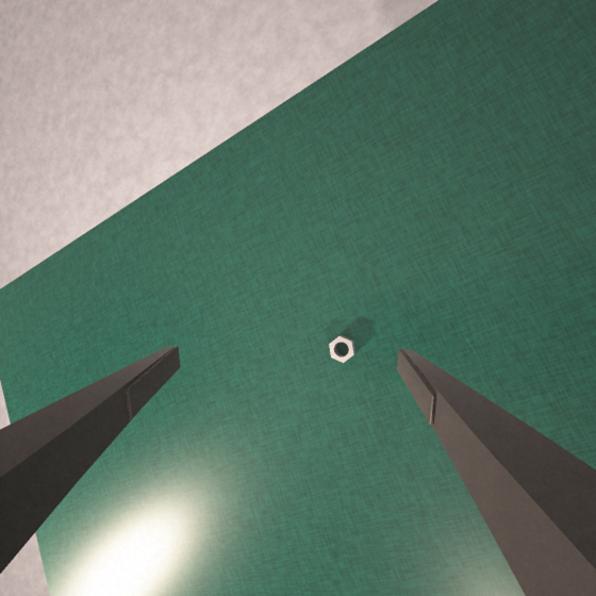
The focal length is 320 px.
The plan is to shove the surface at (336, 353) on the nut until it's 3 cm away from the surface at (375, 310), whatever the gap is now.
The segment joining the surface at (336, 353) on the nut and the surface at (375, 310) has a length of 5 cm.
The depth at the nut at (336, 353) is 27 cm.
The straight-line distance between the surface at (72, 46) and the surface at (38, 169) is 70 cm.
